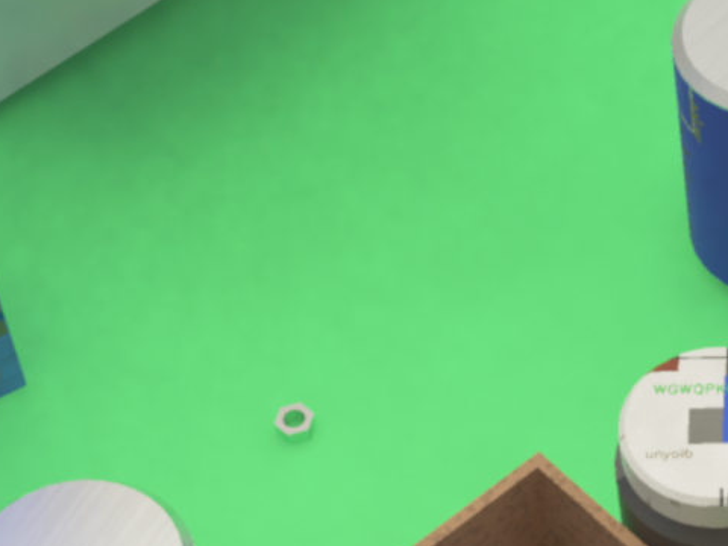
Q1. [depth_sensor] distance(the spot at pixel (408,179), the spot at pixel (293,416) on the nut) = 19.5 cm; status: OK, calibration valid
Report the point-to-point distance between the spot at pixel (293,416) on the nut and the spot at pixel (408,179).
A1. 19.5 cm

